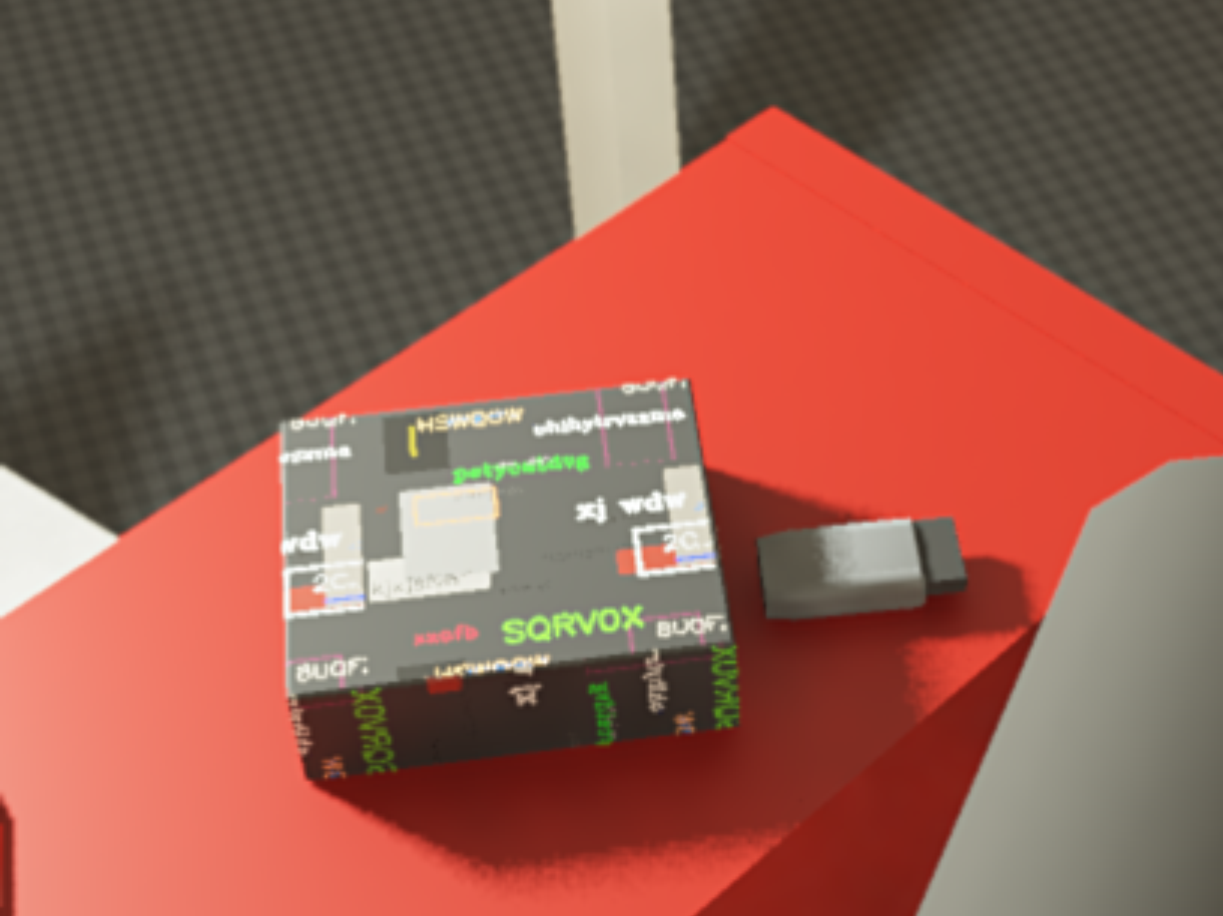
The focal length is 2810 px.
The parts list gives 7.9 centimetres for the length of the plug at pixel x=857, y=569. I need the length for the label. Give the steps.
Physical size = 7.9 cm (from the question)
No estimate is needed, so the answer is 7.9 cm.
